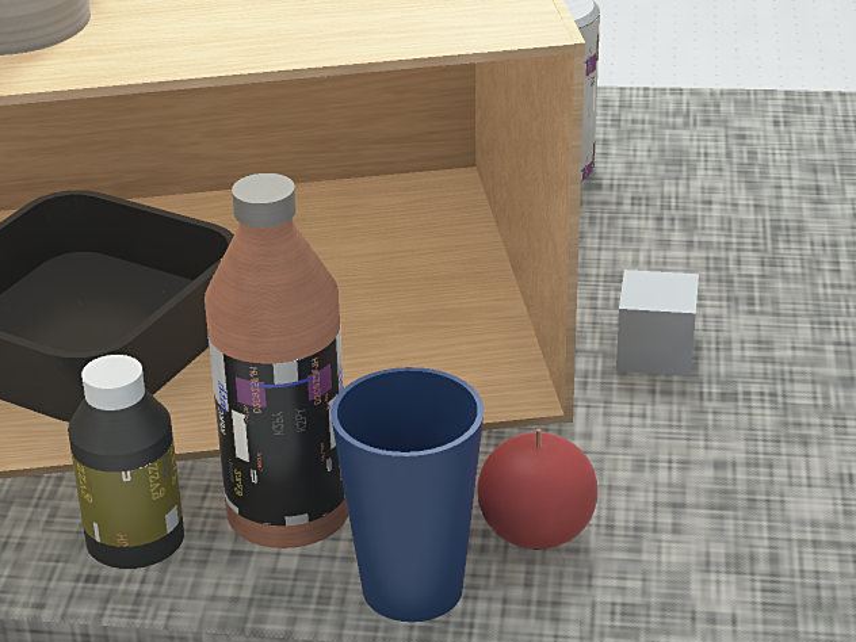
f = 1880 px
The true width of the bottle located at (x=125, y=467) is 5.1 cm.
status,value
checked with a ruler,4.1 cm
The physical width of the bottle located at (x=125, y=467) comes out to 4.1 cm.
